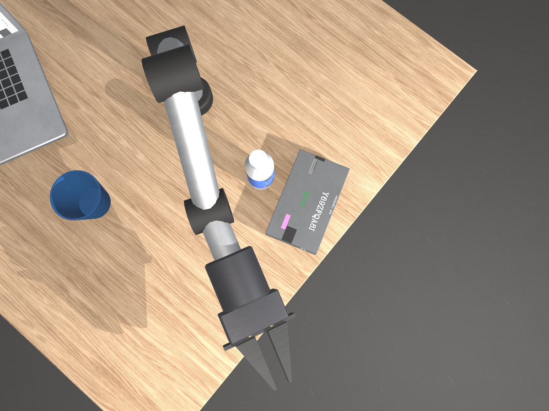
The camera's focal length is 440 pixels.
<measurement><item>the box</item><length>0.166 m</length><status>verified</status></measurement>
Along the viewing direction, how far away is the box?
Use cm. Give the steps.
Real size = 16.6 cm (your figure)
Endpoints: (290, 245), (324, 159)
Apparent size = √((324 - 290)² + (245 - 159)²) = 92 px
Distance = focal length · real size / apparent size = 440 · 16.6 / 92 = 79.4 cm
